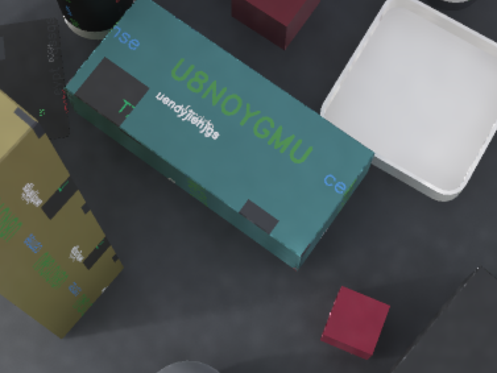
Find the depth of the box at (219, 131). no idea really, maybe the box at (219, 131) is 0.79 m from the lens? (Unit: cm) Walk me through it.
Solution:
Physical span ≈ 8.6 cm
Edges: (177, 184), (256, 73)
Apparent span = √((256 - 177)² + (184 - 73)²) = 136 px
Focal length ≈ 1150 px
Distance from the camera = focal length · physical span / apparent span = 1150 · 8.6 / 136 = 72.7 cm
